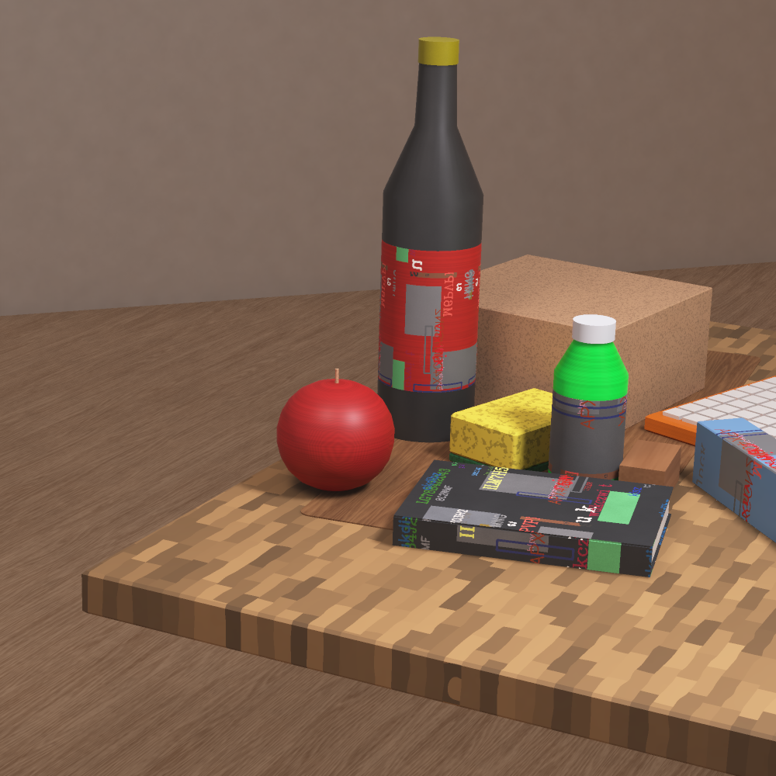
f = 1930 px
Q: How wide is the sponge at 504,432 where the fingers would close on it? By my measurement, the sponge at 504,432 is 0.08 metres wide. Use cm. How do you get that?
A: True span: about 8.0 cm, as given
So the width is 8.0 cm.
